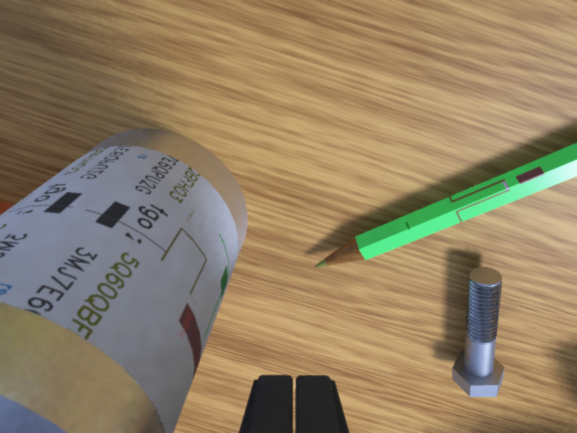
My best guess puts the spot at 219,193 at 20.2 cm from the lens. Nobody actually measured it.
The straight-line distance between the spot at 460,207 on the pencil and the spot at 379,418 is 11.3 cm.
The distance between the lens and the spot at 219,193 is 12.3 cm.
